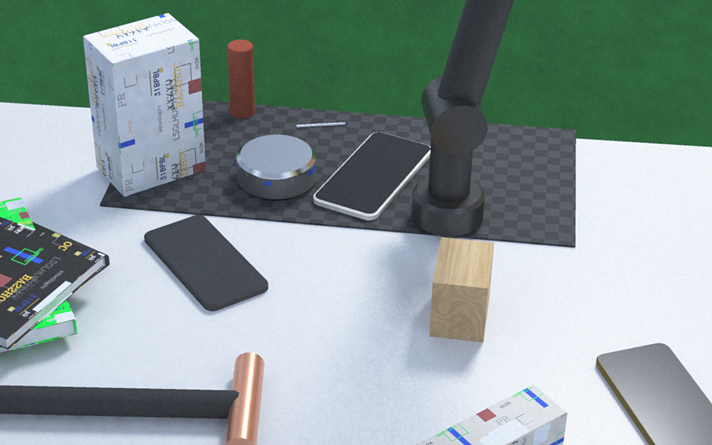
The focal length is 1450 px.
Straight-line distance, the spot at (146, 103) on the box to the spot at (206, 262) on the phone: 0.19 m.
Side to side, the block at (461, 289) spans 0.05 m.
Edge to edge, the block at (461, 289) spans 0.05 m.
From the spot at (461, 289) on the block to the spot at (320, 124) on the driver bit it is 0.38 m.
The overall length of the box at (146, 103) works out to 0.17 m.
